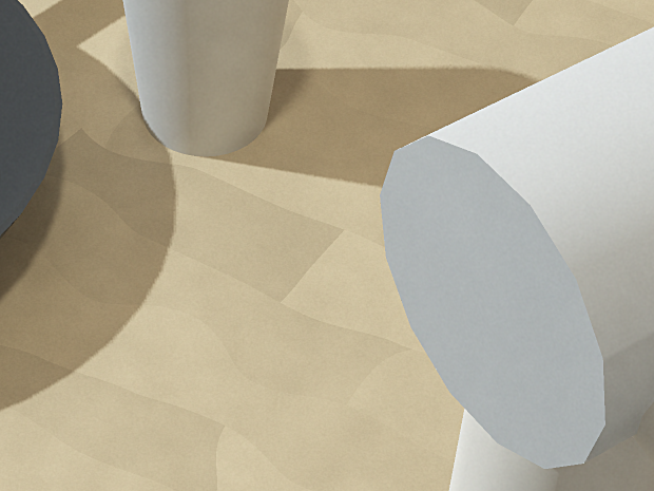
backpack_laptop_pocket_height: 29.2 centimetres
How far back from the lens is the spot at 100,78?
The camera is 104 centimetres from the spot at 100,78.
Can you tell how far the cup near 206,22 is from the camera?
Roughly 94.2 centimetres from the viewpoint.
